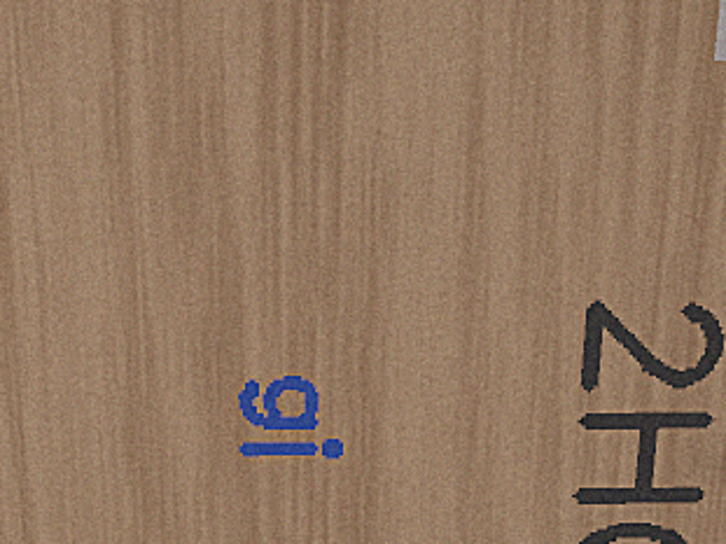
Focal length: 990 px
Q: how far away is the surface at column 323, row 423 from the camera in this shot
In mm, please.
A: 127 millimeters
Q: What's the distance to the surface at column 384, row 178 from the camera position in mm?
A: 123 millimeters
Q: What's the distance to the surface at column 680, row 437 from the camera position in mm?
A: 133 millimeters
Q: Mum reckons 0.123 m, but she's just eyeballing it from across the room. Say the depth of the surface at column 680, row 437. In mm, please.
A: 133 millimeters
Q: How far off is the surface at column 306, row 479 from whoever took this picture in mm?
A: 129 millimeters
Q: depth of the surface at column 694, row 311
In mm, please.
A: 130 millimeters
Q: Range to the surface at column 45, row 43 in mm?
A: 116 millimeters
